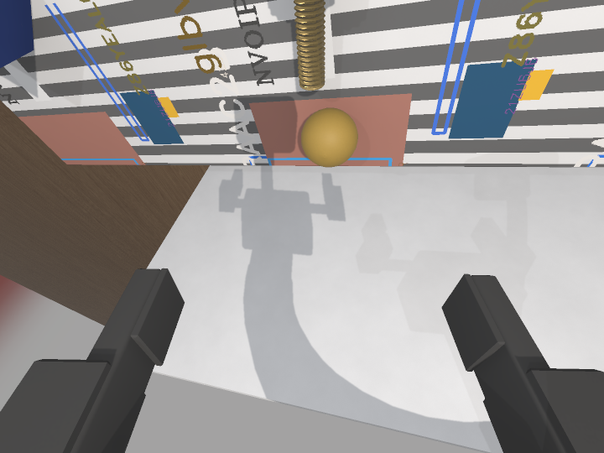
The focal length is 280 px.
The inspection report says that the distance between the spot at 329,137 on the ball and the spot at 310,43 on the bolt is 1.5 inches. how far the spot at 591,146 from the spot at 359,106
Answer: 4.4 inches
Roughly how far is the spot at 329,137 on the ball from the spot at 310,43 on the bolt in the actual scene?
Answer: 1.5 inches
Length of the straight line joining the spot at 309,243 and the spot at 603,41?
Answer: 10.1 inches
